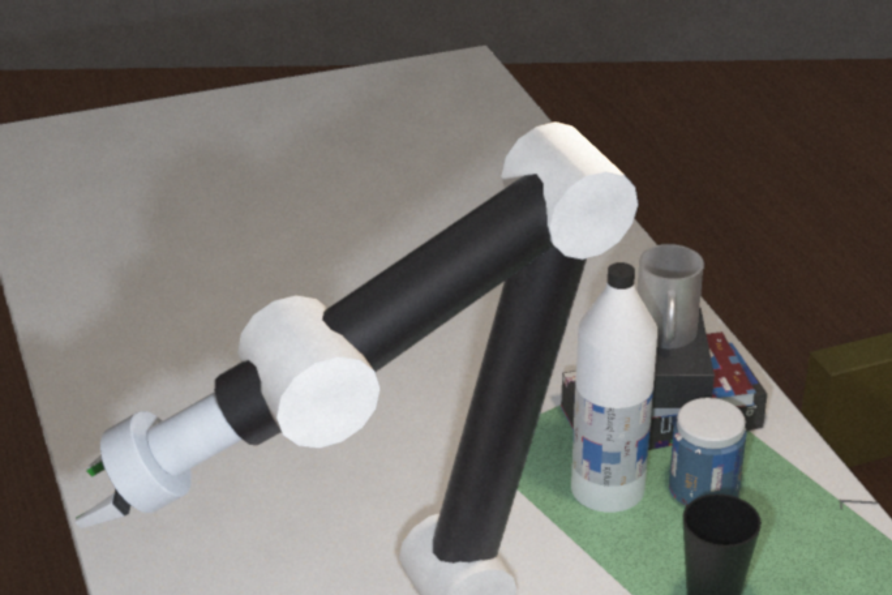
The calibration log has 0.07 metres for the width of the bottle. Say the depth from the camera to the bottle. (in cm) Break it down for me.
Physical size: about 7.0 cm (from the question)
Edge pixels: (575, 385), (652, 389)
Apparent size = sqrt((652 - 575)^2 + (389 - 385)^2) = 77 px
Focal length: about 1680 px
Depth = focal length * physical size / apparent size = 1680 * 7.0 / 77 = 152.7 cm
